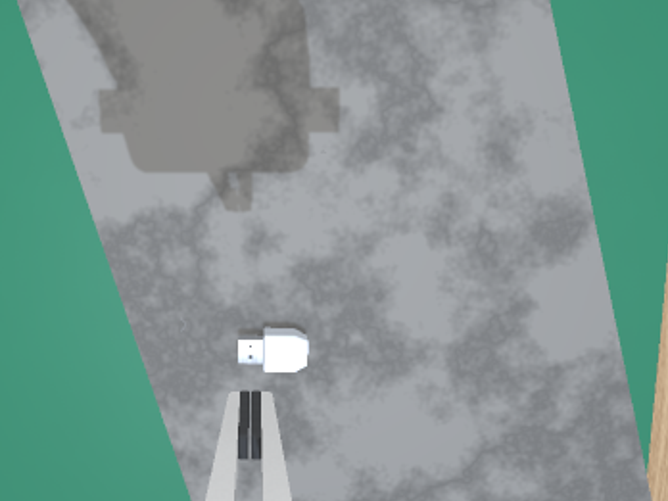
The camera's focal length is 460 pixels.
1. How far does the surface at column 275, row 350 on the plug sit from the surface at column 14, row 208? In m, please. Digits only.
0.137
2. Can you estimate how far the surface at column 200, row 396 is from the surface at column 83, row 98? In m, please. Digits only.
0.151
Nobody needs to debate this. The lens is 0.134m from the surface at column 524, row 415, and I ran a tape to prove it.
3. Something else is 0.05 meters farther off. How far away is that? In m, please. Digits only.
0.184
